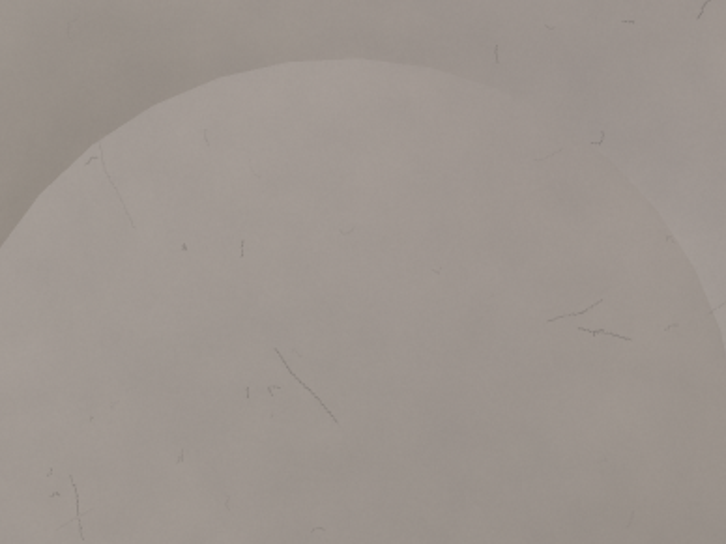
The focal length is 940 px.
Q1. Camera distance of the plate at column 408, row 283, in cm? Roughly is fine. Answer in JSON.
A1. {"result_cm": 18}

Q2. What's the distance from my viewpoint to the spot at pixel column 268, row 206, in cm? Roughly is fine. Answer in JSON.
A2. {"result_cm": 18}

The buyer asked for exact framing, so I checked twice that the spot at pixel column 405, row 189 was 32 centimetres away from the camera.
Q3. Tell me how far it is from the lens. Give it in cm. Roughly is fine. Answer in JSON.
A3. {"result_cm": 32}

